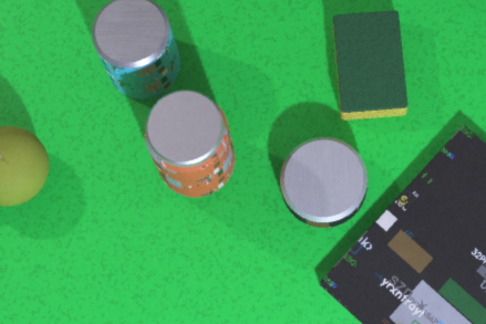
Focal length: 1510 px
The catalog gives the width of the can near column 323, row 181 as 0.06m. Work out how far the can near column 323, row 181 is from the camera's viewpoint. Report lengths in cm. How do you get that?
Actual size = 6.0 cm, as given
Opposite edges: (280, 182), (366, 182)
Size in the image = 366 - 280 = 86 px
Distance = focal length × actual size / size in the image = 1510 × 6.0 / 86 = 105.3 cm
